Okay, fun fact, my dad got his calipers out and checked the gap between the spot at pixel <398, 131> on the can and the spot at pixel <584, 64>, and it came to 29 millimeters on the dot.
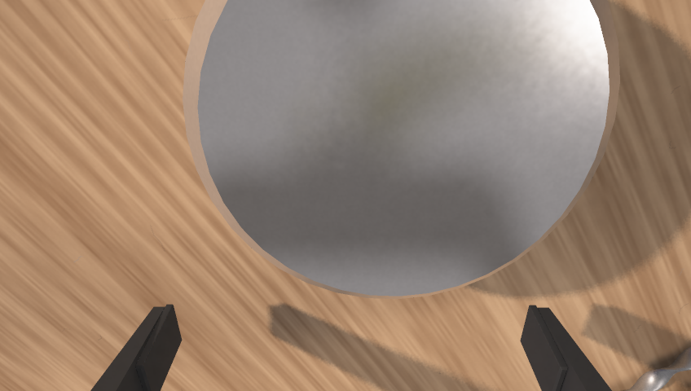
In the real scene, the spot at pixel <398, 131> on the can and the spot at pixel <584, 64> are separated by 29 millimeters, point to point.
